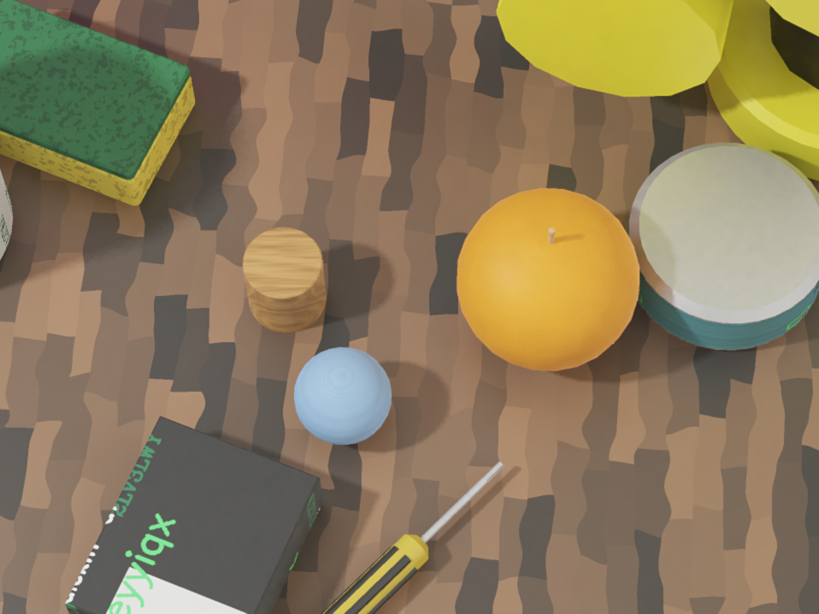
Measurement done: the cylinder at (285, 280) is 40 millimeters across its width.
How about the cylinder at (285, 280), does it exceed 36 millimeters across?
yes
